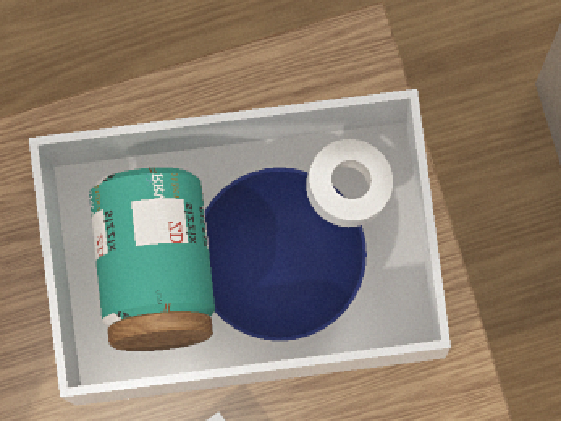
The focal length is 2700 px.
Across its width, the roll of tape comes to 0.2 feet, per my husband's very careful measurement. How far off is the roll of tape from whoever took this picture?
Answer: 6.4 feet
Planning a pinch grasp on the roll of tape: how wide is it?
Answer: 0.2 feet
